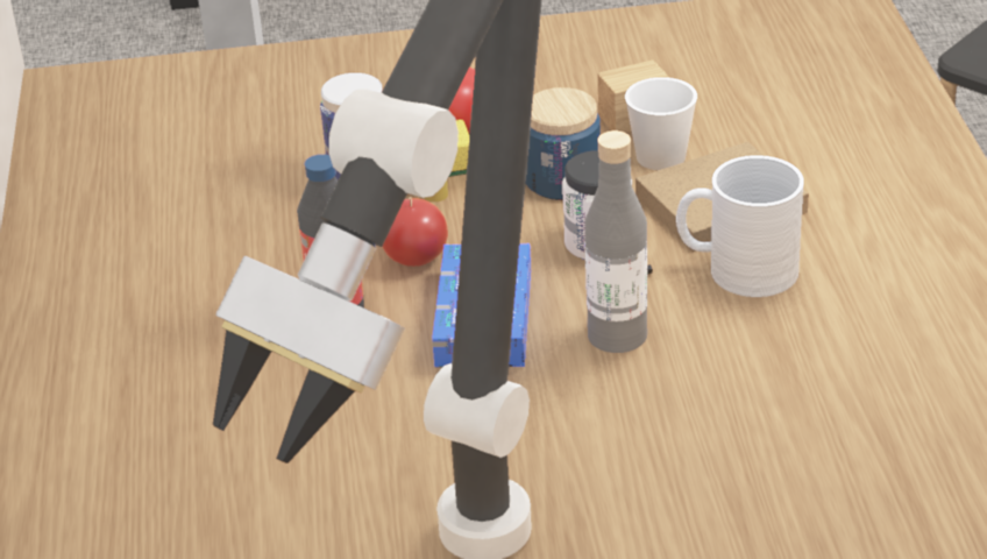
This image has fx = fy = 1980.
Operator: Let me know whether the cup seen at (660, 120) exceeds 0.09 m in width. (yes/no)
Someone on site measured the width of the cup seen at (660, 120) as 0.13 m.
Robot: yes
